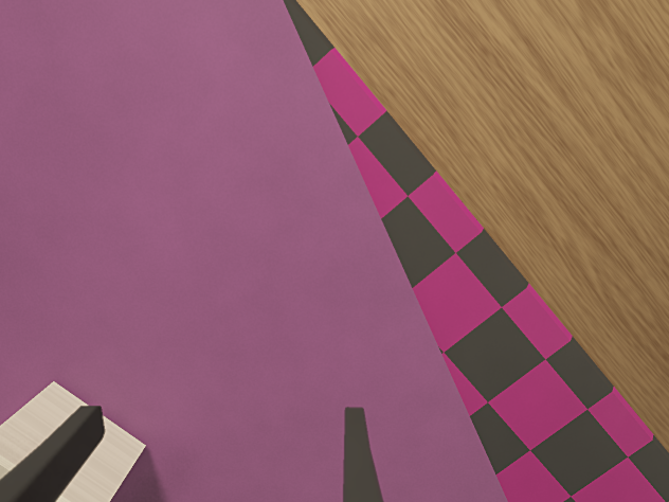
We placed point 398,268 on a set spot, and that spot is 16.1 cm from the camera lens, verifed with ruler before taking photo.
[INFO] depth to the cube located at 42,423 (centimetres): 15.3
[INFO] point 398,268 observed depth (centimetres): 16.1
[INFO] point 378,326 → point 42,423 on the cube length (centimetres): 10.7
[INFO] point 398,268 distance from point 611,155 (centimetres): 66.9
